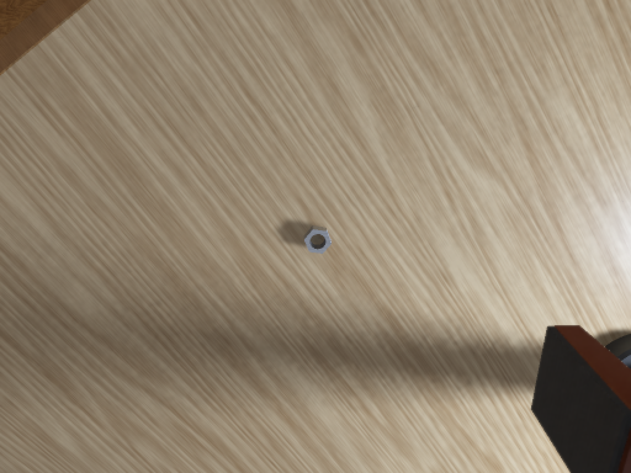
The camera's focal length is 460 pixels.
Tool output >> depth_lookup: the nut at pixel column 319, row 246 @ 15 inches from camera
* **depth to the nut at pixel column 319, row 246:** 15 inches
